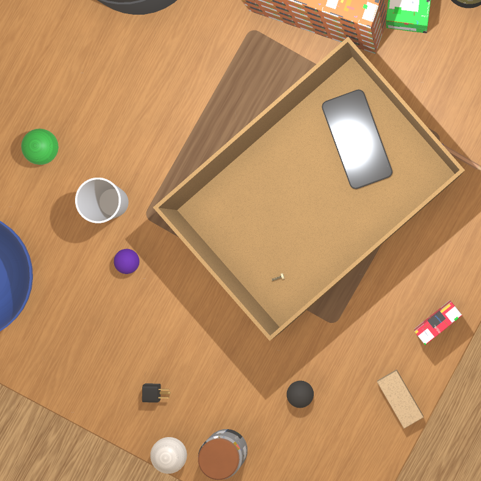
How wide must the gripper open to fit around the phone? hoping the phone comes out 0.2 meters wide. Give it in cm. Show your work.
Distance from the camera ≈ 218.8 cm
Endpoints: (335, 146), (378, 131)
Apparent size = √((378 − 335)² + (146 − 131)²) = 46 px
Focal length ≈ 1390 px
Real size = distance from the camera × apparent size / focal length = 218.8 × 46 / 1390 = 7.2 cm
